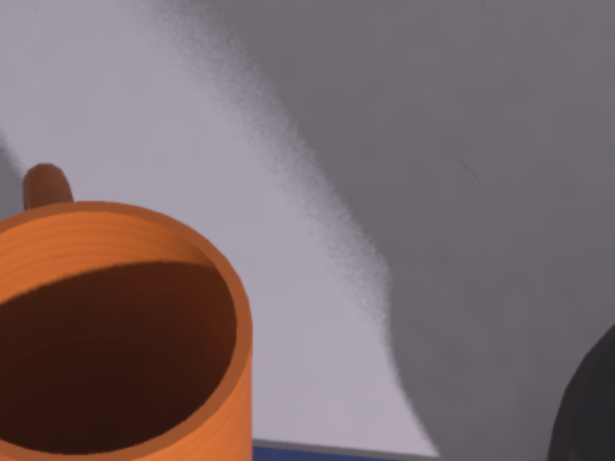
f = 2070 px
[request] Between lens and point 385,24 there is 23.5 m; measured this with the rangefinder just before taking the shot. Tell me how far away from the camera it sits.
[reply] It looks closer to 23.5 in, so I'd double-check that 23.5 m.
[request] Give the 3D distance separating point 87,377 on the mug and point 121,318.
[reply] about 0.9 in
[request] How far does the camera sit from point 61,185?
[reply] about 17.6 in
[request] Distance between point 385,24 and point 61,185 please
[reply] about 6.9 in
